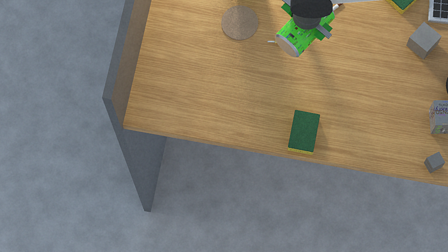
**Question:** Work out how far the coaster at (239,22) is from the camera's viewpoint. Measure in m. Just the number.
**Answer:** 2.68

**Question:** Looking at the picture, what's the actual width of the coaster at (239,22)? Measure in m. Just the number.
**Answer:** 0.09

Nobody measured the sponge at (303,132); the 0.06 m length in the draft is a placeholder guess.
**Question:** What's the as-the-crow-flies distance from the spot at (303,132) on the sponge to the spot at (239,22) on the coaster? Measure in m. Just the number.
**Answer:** 0.32

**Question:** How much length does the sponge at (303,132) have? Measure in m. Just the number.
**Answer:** 0.1

